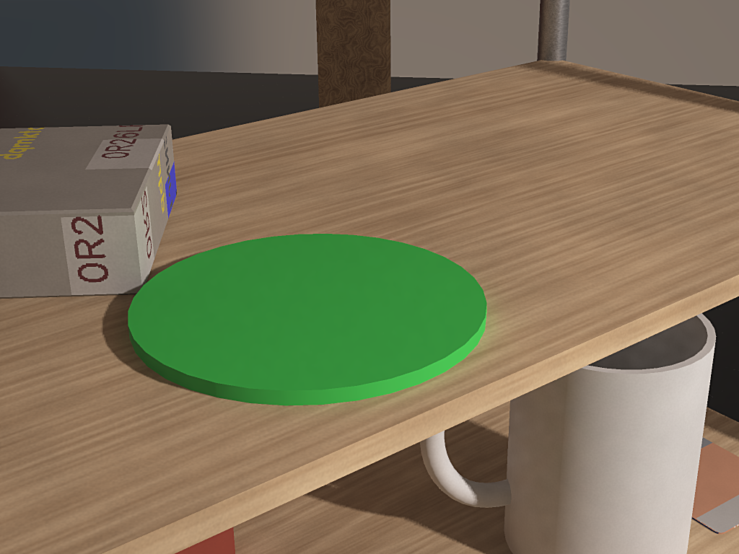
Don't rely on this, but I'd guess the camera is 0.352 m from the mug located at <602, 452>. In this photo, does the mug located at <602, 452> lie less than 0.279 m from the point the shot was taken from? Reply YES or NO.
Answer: NO
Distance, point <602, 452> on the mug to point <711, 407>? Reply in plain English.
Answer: About 1.716 m, straight-line.
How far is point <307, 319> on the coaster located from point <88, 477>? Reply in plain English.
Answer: The distance is about 0.078 m.
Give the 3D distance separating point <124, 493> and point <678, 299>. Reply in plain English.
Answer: 0.162 m or so.
